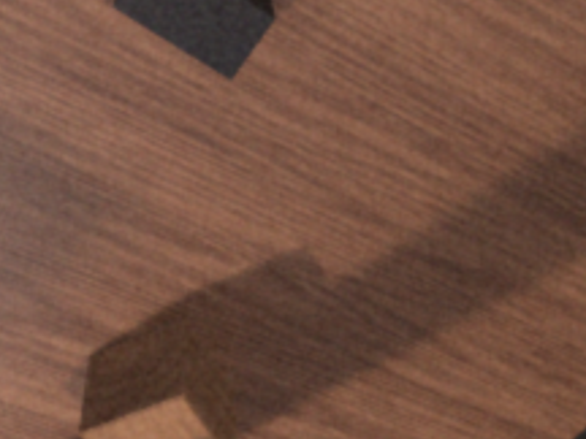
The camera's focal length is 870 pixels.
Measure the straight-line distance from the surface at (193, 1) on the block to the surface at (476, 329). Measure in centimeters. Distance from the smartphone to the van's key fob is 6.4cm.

The distance is about 22.7cm.

